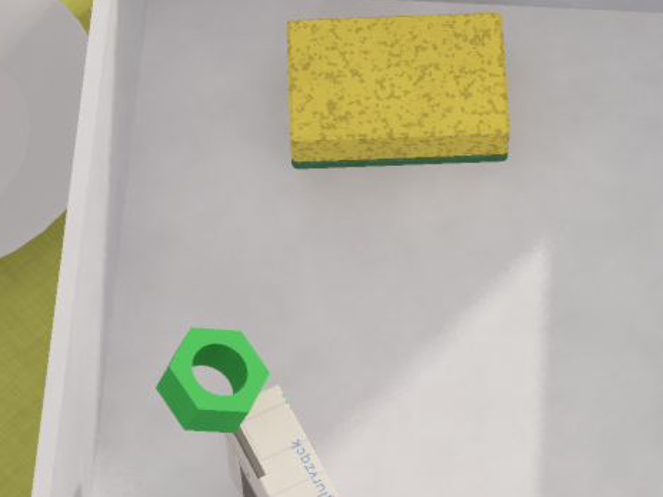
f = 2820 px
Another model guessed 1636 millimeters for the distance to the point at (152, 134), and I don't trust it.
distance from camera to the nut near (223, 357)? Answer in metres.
1.196
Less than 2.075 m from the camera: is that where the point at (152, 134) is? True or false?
True
